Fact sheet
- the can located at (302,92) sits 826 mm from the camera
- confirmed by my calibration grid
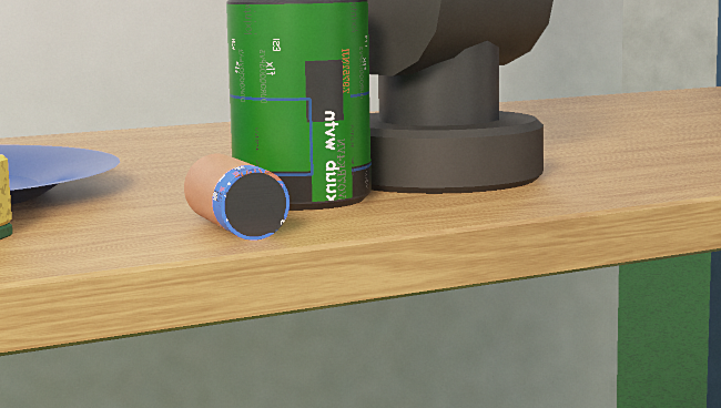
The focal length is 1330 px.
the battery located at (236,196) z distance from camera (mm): 742
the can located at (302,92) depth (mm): 826
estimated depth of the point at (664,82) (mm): 4812
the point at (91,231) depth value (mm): 788
